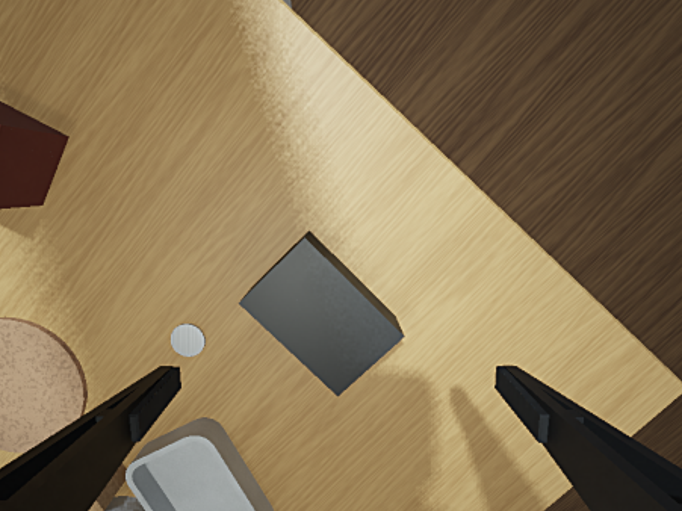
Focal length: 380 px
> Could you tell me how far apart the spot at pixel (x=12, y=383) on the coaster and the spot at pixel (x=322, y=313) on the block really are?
21.9 centimetres
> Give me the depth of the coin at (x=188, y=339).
24.3 centimetres
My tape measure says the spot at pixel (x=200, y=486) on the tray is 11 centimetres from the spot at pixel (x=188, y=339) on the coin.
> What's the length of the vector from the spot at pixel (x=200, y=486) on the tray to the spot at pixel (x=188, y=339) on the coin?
11 centimetres
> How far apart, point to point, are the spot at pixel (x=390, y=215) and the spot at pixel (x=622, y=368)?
18.5 centimetres
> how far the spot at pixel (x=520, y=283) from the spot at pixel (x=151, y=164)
24.4 centimetres
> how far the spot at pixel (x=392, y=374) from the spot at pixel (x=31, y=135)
25.5 centimetres
